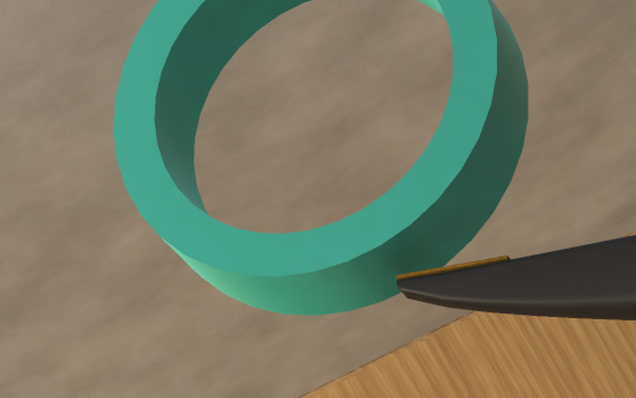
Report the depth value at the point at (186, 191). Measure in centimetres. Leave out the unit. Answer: 75.6
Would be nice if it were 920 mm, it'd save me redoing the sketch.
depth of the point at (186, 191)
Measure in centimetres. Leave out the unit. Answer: 75.6
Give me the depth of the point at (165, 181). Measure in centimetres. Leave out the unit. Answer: 74.6
